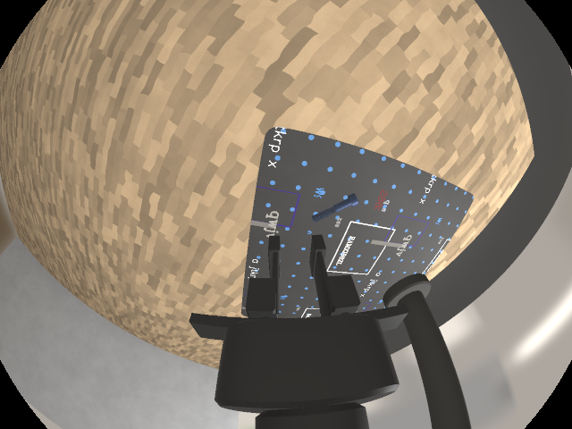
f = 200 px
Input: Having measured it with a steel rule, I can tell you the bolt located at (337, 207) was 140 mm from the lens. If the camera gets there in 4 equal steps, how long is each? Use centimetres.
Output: 3.5 cm
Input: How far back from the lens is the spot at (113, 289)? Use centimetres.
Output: about 22.5 cm
